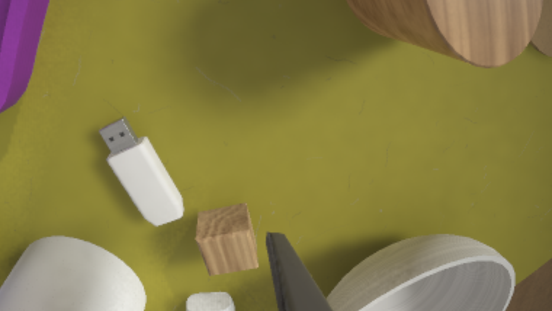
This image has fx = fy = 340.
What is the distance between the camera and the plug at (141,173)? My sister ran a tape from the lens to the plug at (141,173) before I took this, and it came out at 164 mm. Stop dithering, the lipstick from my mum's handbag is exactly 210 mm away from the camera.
164 mm.
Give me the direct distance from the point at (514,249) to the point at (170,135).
320 mm.
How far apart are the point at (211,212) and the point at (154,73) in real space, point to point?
84 mm.
